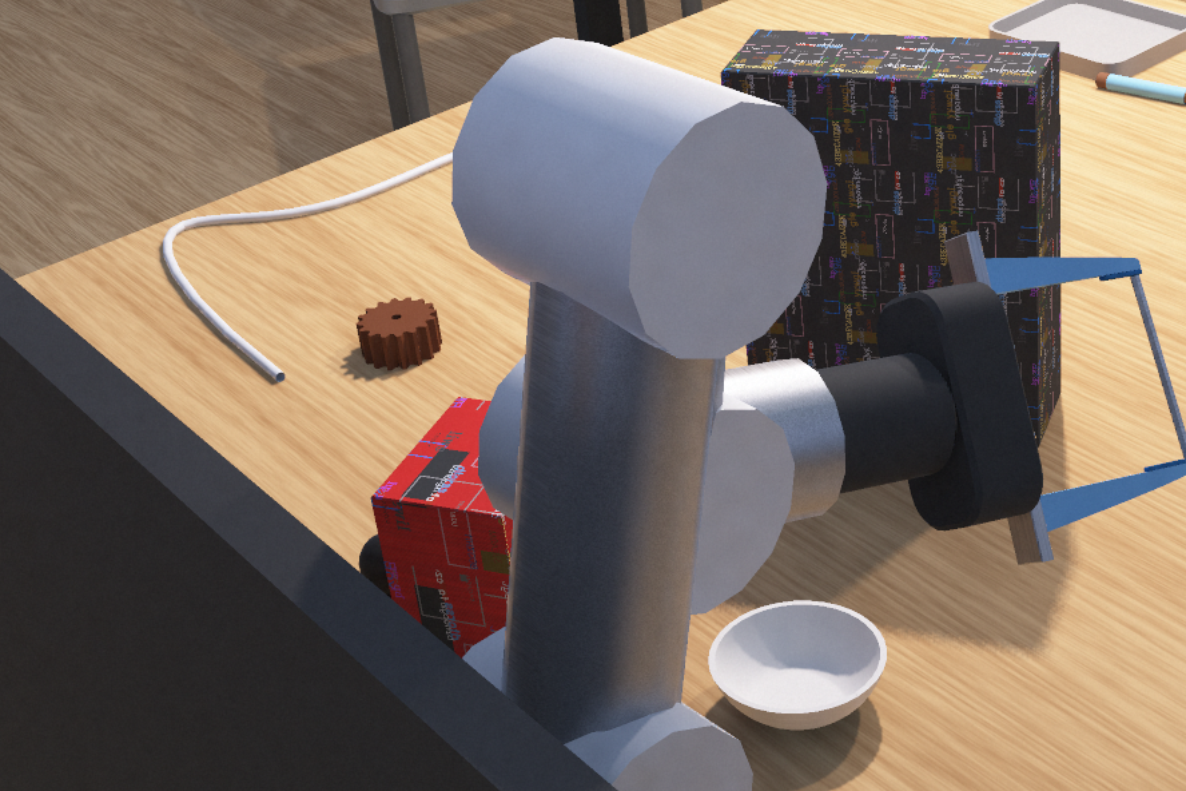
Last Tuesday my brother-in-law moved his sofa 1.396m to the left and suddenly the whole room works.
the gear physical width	0.05m
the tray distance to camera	1.605m
